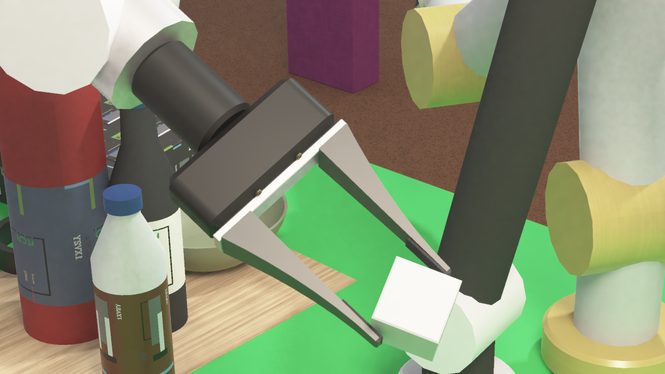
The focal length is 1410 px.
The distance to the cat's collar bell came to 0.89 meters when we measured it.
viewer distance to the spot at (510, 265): 1.055 meters
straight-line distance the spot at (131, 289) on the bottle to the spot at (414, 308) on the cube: 0.352 meters
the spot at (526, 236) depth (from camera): 1.404 meters
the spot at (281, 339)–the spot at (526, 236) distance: 0.3 meters
